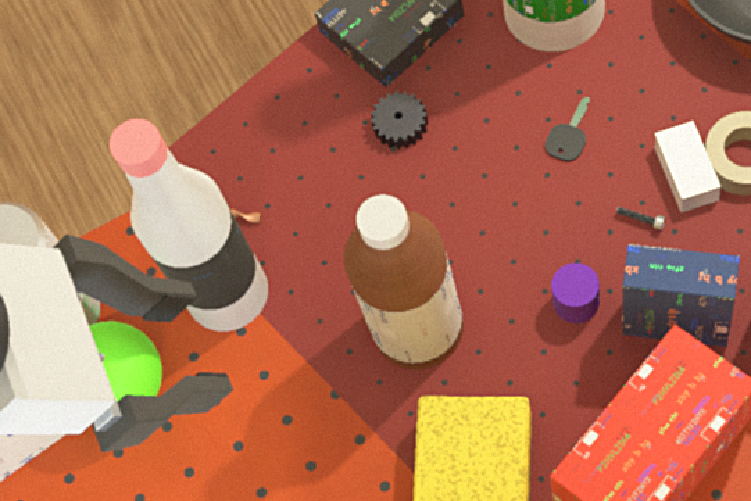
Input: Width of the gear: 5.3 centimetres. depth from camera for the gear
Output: around 154.5 centimetres
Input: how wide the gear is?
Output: 5.3 centimetres
